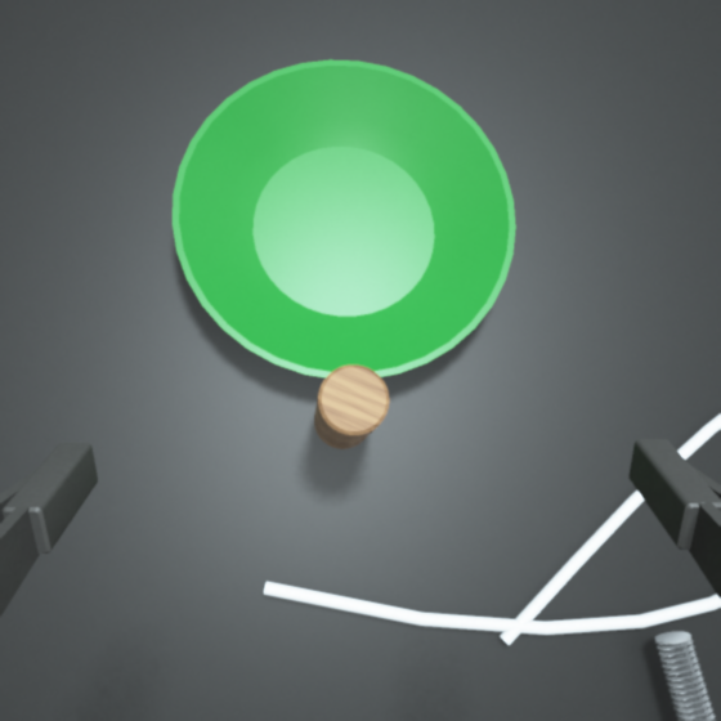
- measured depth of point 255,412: 31 centimeters
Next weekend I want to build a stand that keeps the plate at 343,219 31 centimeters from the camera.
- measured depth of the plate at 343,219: 33.1 centimeters
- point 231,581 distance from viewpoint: 29.3 centimeters
